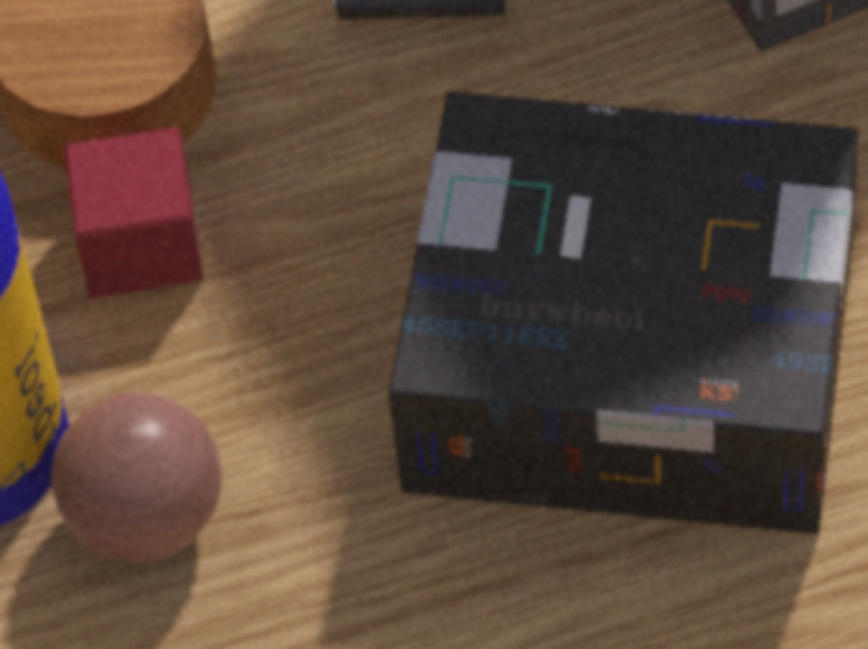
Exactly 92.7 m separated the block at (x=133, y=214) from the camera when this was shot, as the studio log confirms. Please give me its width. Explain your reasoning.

92.7 m can't be right, so I'll go by the picture.
Depth ≈ 92.7 cm
Opposite edges: (75, 222), (190, 204)
Size in pixels = √((190 − 75)² + (222 − 204)²) = 116 px
Focal length ≈ 3810 px
True size = depth × size in pixels / focal length = 92.7 × 116 / 3810 = 2.8 cm
